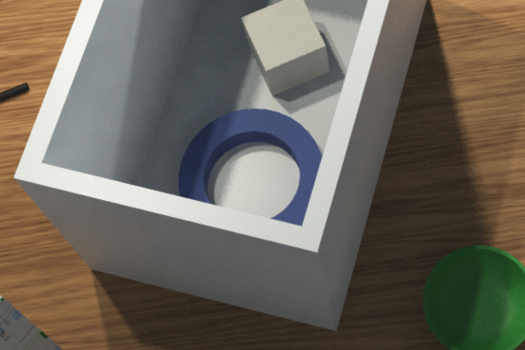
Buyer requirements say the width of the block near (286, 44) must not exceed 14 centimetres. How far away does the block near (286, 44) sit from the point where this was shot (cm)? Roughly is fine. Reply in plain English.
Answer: The block near (286, 44) sits 106 centimetres from the camera.
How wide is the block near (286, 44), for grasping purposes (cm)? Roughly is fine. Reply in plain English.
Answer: Measured across, the block near (286, 44) comes to 5 centimetres.
